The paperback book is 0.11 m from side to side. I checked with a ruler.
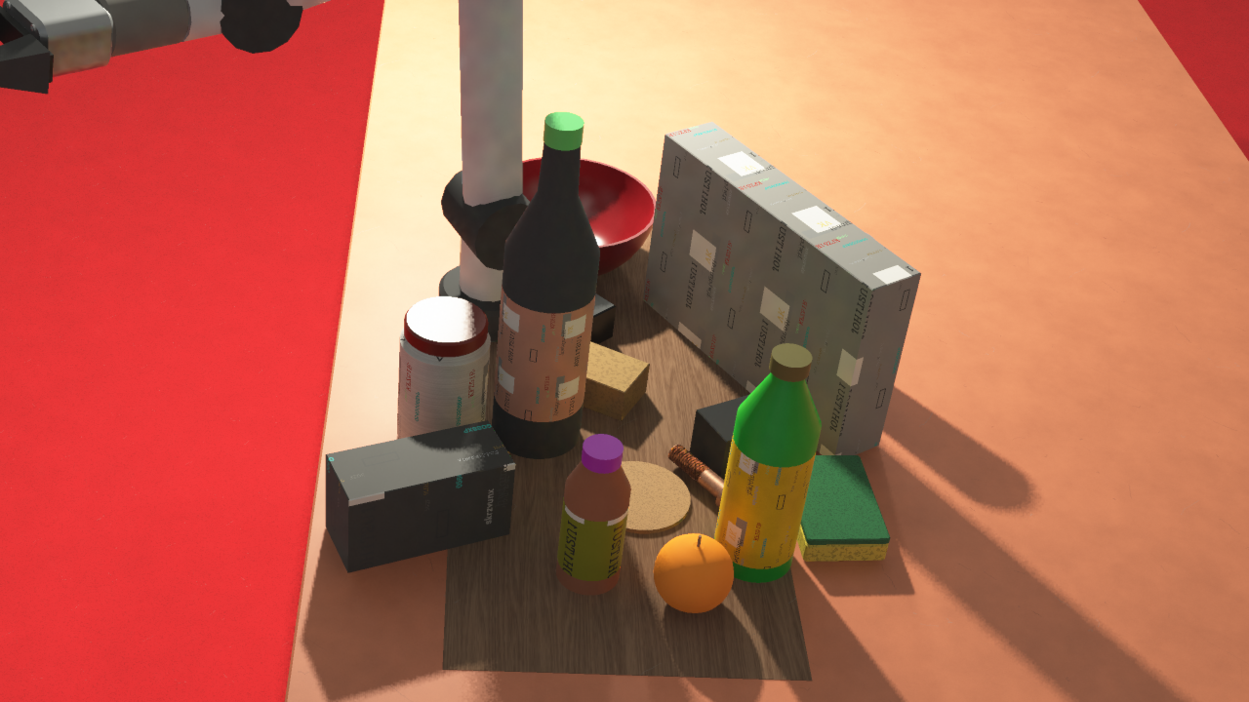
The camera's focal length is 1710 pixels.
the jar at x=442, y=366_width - 0.07 m.
